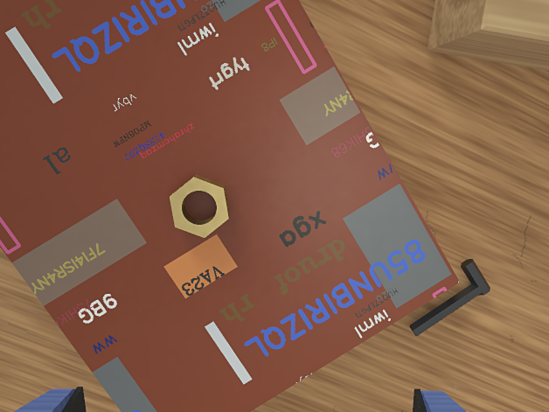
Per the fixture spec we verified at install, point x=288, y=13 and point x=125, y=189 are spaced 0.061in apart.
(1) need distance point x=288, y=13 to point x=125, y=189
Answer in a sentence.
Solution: I think there's been a mix-up: it looks like 3.4in, not 0.061in.
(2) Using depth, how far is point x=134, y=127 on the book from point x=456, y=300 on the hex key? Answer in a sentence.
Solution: I'd say 6.1in.
